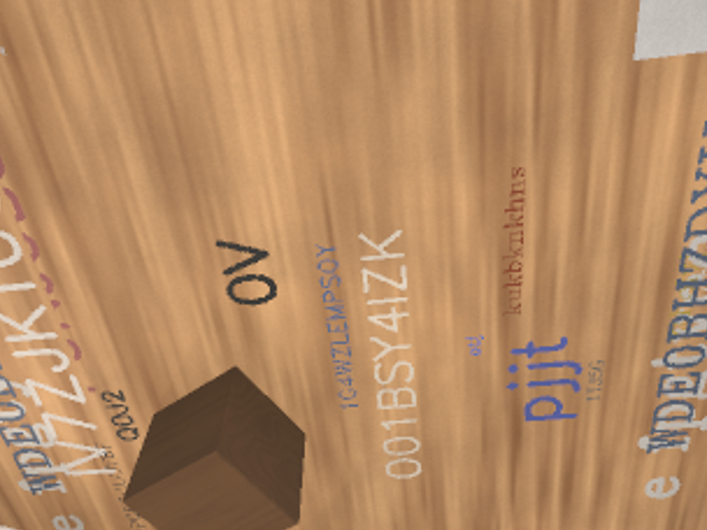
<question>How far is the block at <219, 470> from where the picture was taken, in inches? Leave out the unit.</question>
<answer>7.4</answer>
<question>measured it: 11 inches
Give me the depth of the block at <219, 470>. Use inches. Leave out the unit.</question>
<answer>11</answer>
